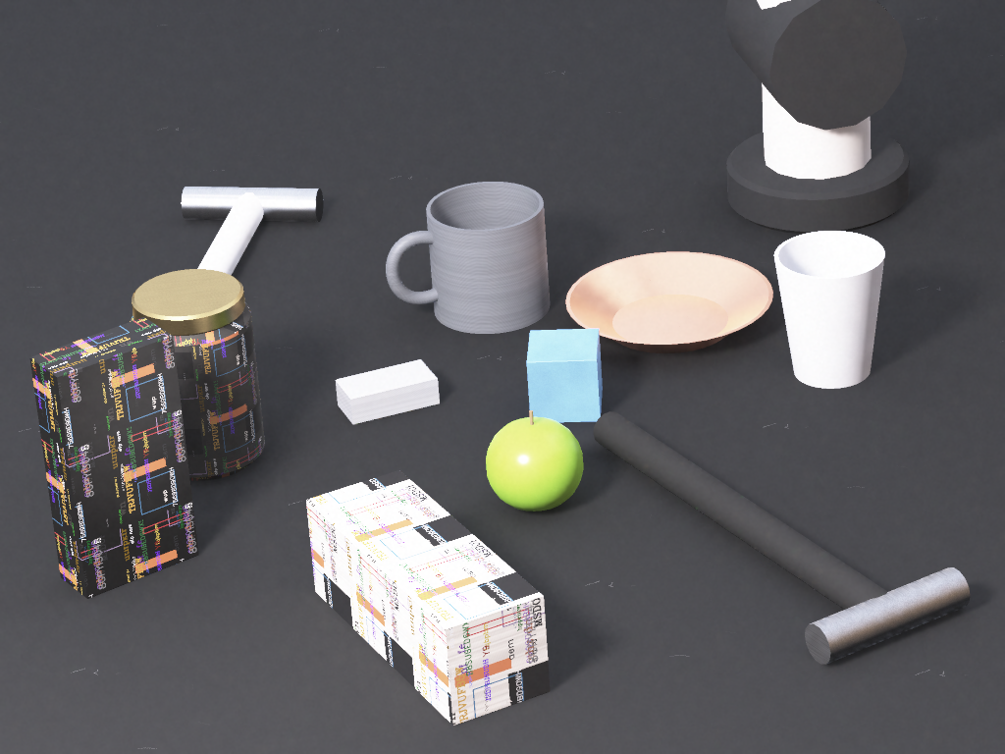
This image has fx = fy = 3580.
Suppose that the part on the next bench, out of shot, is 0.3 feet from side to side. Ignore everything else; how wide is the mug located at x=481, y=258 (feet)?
0.4
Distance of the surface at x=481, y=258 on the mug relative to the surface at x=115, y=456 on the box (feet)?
1.3
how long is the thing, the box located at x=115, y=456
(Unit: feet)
0.6
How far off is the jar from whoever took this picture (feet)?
8
